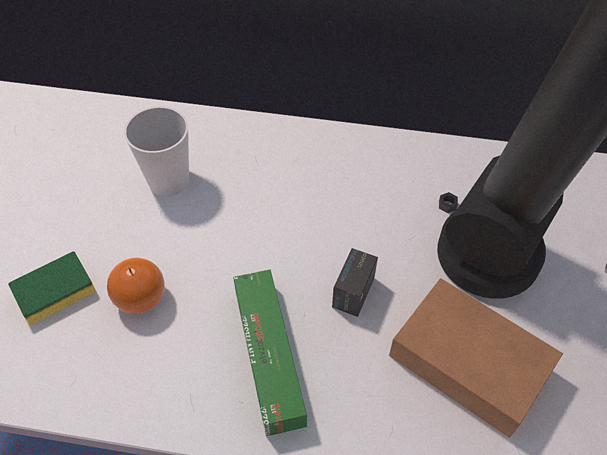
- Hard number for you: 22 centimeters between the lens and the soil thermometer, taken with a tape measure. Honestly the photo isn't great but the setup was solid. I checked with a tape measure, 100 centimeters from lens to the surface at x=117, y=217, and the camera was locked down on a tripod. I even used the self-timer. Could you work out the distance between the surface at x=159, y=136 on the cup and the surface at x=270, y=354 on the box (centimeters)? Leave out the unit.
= 38
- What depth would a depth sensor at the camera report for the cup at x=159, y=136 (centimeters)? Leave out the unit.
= 101
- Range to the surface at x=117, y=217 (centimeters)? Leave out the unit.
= 100
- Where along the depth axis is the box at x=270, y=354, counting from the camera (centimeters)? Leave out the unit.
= 83
